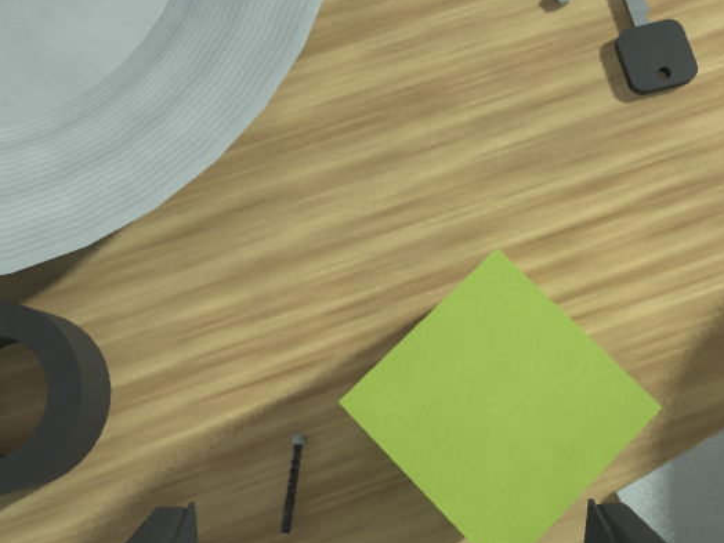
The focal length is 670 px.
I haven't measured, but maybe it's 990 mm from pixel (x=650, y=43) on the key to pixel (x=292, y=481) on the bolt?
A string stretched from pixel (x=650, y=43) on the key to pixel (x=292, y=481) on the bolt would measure 166 mm.
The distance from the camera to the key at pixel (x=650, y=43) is 204 mm.
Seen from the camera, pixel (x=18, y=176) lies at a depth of 192 mm.
